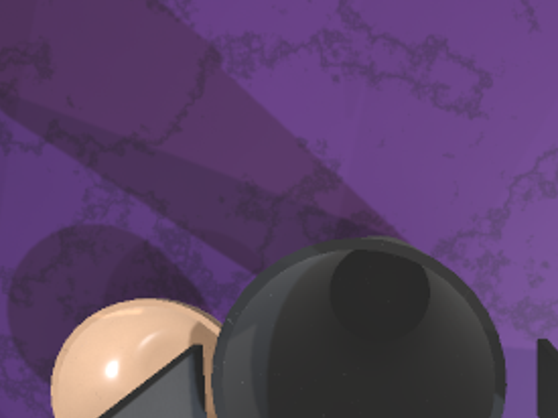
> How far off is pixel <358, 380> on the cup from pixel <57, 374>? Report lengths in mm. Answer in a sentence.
As the crow flies, pixel <358, 380> on the cup to pixel <57, 374> is 133 millimetres.
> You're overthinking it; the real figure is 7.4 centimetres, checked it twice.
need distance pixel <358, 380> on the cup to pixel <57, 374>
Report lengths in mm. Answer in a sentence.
Taking depth into account, pixel <358, 380> on the cup and pixel <57, 374> are 74 millimetres apart.
